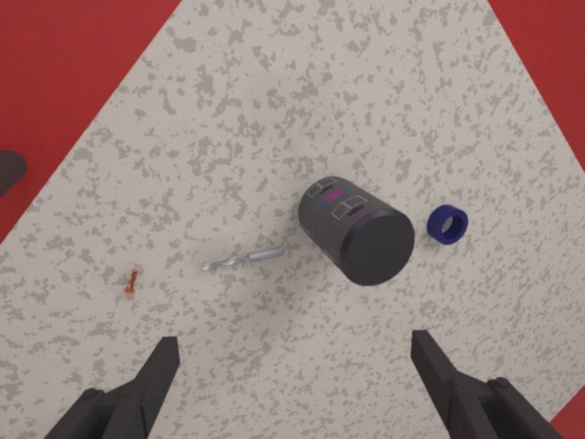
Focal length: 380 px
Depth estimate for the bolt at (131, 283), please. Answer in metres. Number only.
0.37
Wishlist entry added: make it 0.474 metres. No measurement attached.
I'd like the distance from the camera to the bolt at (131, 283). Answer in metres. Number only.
0.37
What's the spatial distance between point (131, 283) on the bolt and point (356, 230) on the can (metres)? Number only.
0.223
